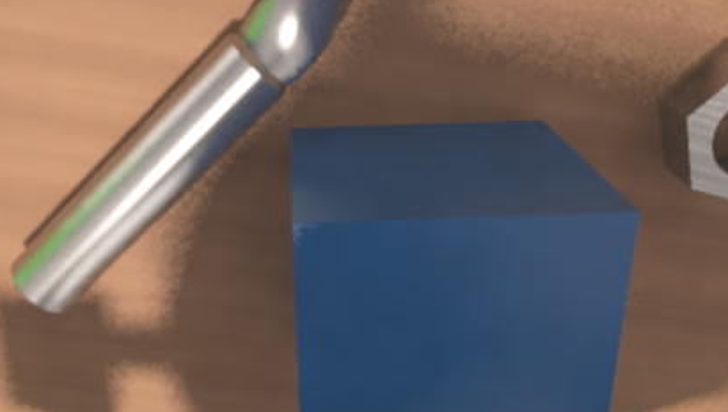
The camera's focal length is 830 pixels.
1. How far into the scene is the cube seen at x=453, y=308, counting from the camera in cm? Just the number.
9.8
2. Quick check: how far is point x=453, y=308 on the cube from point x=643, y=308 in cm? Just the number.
6.1
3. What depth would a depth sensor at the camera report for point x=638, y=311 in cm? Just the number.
14.6
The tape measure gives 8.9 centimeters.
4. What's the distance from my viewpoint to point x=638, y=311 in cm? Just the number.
8.9
